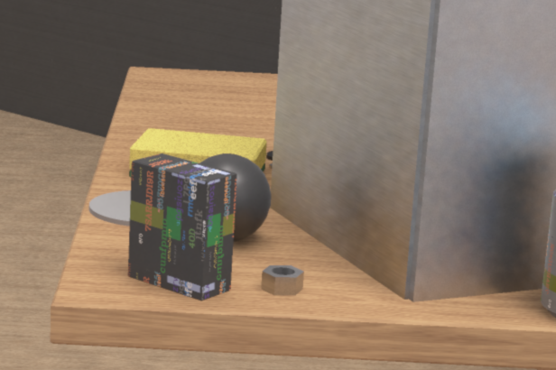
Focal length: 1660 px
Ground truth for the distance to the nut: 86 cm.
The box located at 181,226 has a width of 6 cm.
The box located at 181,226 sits 85 cm from the camera.
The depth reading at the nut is 86 cm.
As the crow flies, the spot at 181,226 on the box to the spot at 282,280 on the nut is 6 cm.
